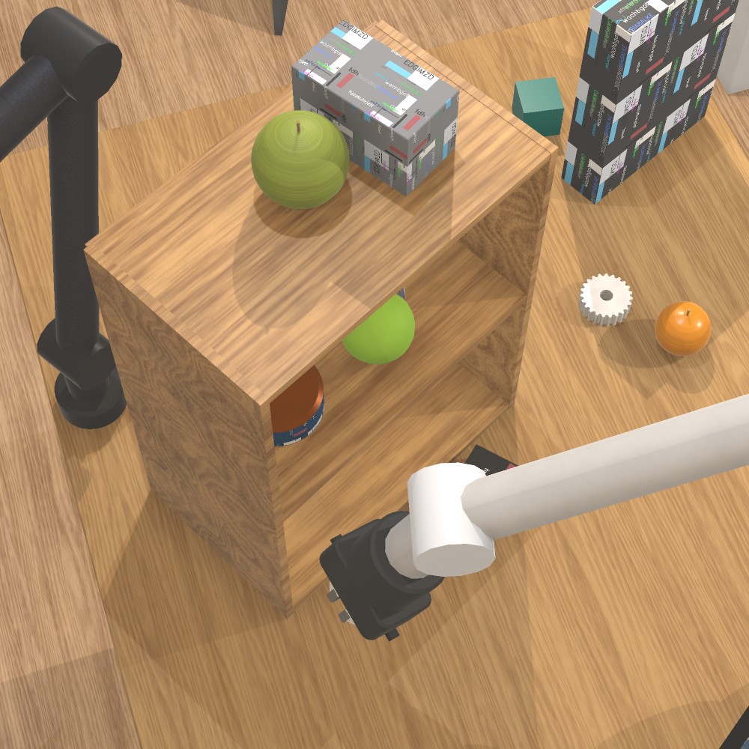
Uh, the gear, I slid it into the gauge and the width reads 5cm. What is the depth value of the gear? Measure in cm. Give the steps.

Real span ≈ 5.0 cm, as given
Opposite edges: (579, 293), (629, 306)
Span in pixels = sqrt((629 - 579)^2 + (306 - 293)^2) = 52 px
Focal length ≈ 1510 px
Distance from the camera = focal length * real span / span in pixels = 1510 * 5.0 / 52 = 145.2 cm
